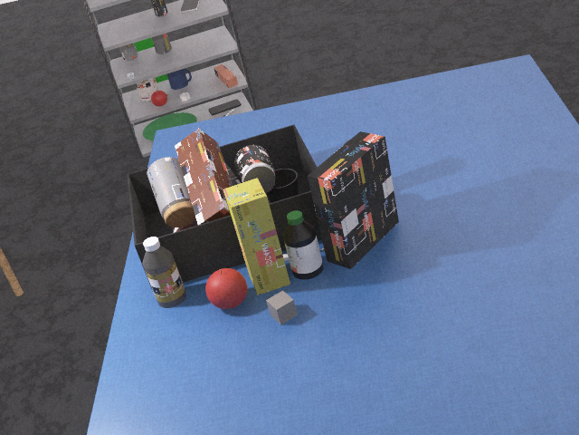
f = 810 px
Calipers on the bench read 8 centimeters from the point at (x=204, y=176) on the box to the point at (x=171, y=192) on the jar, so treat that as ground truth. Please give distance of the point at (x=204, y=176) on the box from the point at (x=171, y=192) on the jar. 8 centimeters
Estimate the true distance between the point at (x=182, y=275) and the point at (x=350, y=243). approx. 37 centimeters
